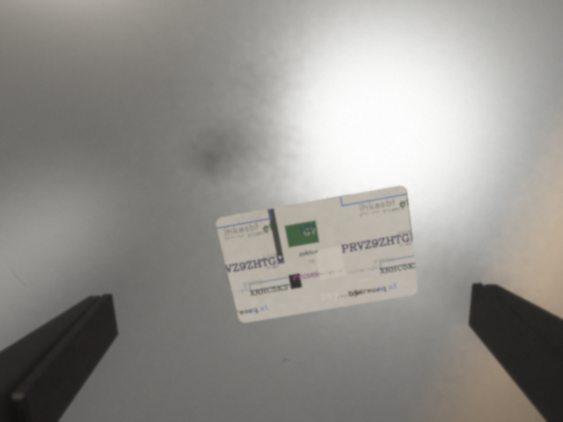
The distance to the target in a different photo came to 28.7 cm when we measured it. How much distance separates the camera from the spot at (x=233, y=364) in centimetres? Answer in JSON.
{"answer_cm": 20.9}
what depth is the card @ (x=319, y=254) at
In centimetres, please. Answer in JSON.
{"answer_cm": 19.2}
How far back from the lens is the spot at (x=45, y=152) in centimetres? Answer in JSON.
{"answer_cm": 17.8}
